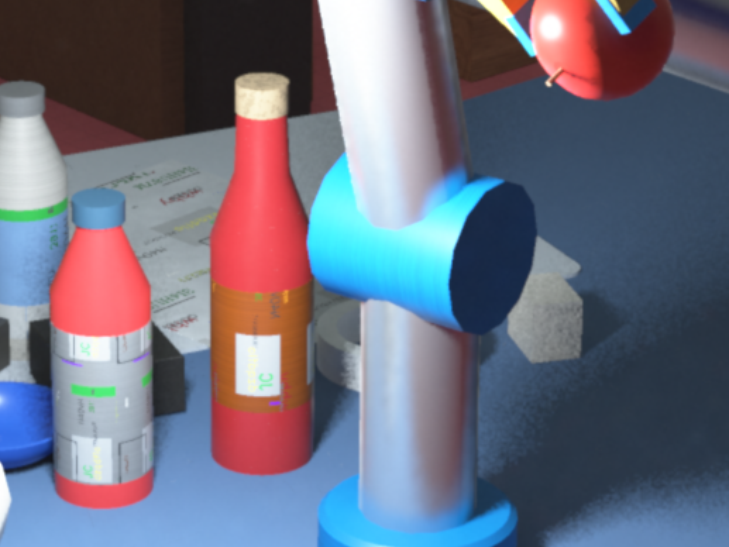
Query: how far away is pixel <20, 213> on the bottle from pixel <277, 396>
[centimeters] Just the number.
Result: 22
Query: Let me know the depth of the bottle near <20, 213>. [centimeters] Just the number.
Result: 198
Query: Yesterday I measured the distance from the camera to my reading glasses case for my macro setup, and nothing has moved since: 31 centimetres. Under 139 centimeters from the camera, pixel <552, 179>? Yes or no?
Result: No
